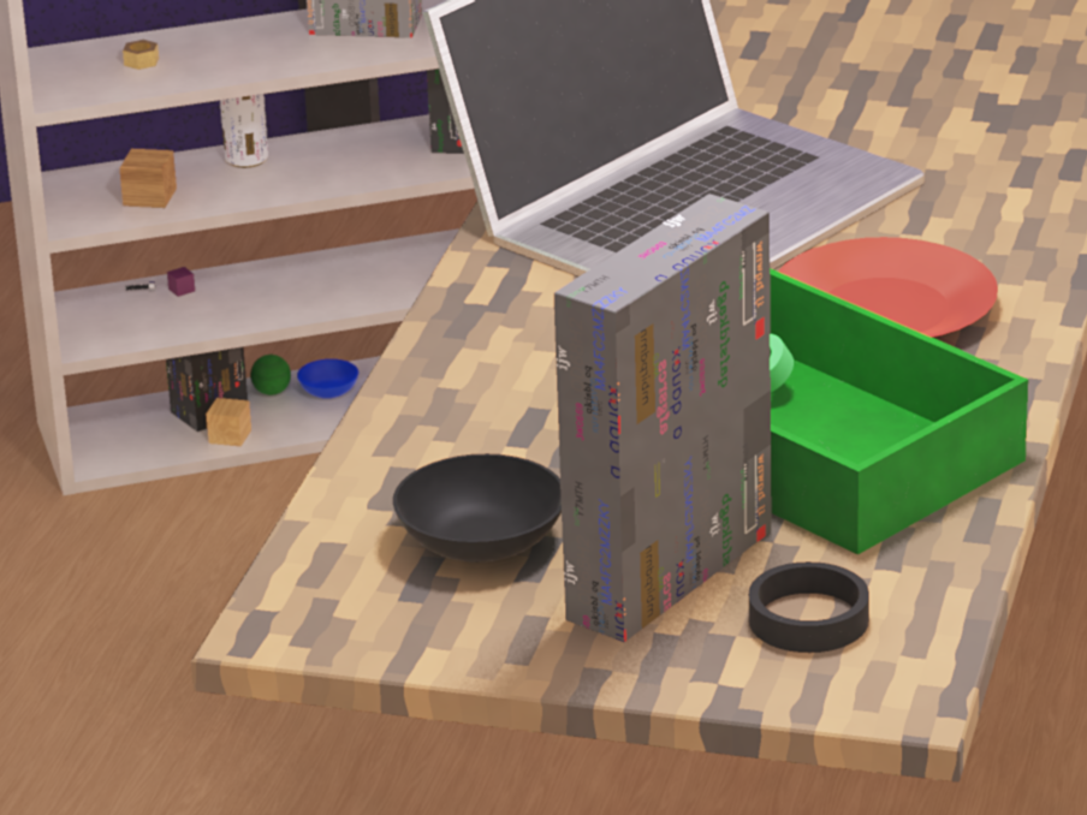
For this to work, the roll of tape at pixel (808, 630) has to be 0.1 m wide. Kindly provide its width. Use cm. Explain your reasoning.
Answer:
Depth ≈ 288.5 cm
Endpoints: (748, 607), (868, 607)
Size in the image = 868 − 748 = 120 px
Focal length ≈ 3870 px
True size = depth × size in the image ÷ focal length = 288.5 × 120 ÷ 3870 = 8.9 cm
